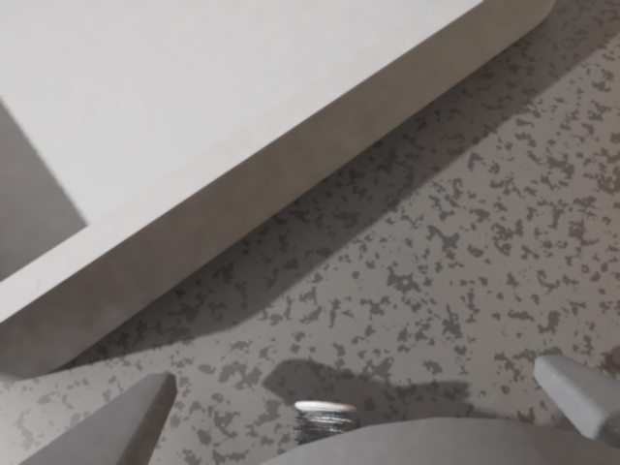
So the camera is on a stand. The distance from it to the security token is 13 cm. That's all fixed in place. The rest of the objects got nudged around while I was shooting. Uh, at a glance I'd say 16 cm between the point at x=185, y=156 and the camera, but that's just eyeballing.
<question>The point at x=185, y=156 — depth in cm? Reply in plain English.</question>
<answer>In camera coordinates, the point at x=185, y=156 has a depth of 14.7 cm.</answer>
